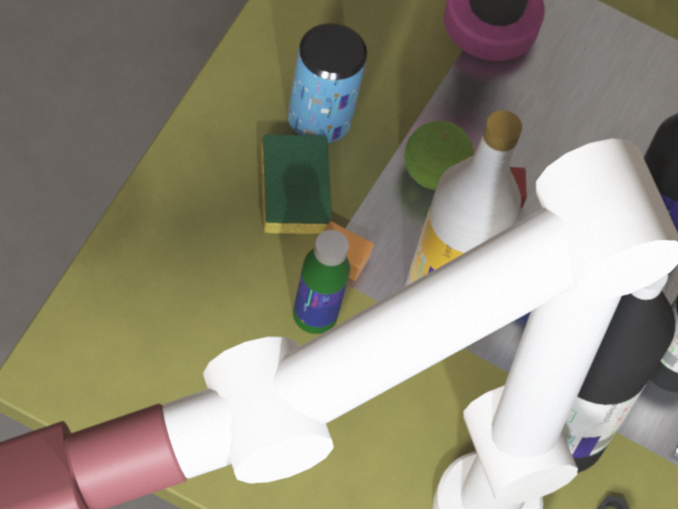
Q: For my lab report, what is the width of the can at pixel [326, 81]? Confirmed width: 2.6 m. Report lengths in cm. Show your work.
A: 2.6 m can't be right, so I'll go by the picture.
Distance ~ 183.6 cm
Endpoints: (294, 74), (358, 89)
Size in pixels = sqrt((358 - 294)**2 + (89 - 74)**2) = 66 px
Focal length ~ 1900 px
True size = distance * size in pixels / focal length = 183.6 * 66 / 1900 = 6.4 cm
